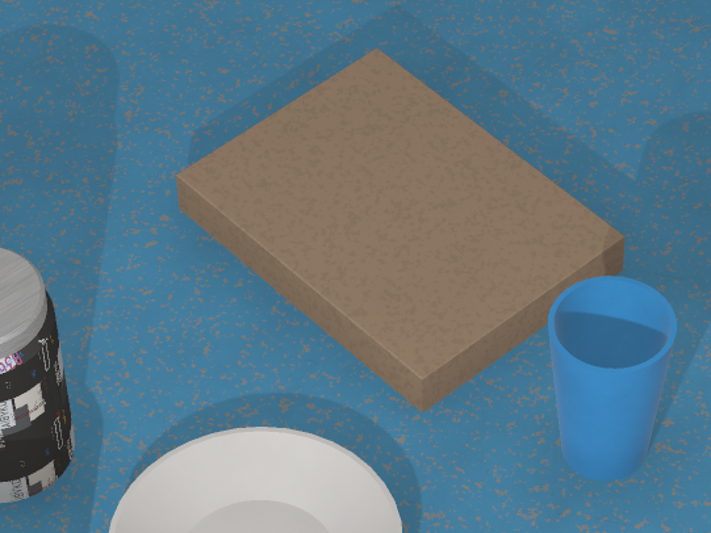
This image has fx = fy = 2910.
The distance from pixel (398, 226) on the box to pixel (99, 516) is 0.24 m.
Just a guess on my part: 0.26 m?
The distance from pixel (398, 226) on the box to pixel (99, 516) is 0.24 m.
